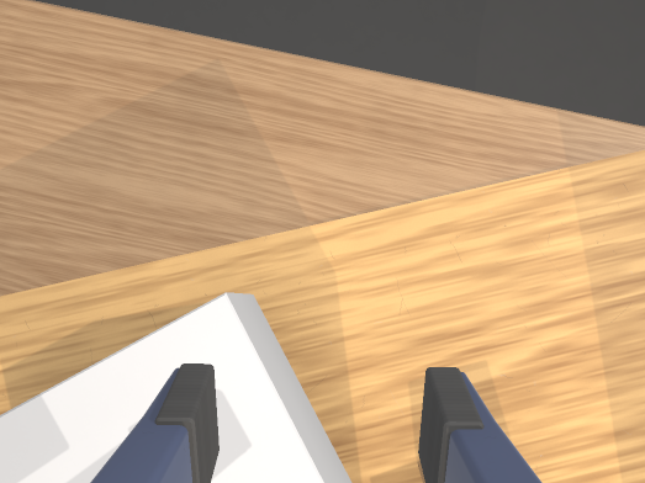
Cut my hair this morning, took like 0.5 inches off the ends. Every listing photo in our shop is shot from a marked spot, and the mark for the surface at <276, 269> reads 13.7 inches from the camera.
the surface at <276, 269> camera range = 13.7 inches
